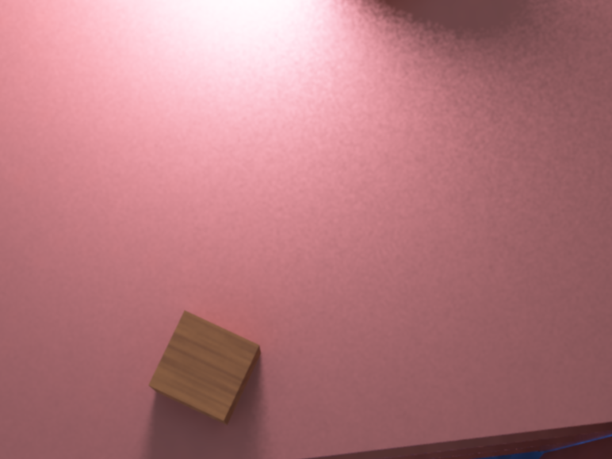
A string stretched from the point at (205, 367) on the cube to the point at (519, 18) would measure 0.206 m.
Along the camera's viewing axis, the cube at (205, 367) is 0.64 m out.
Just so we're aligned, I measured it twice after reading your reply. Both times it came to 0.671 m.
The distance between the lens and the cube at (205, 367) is 0.671 m.
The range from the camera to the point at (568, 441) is 0.981 m.
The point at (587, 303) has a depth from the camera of 0.712 m.
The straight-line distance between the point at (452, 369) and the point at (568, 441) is 0.299 m.
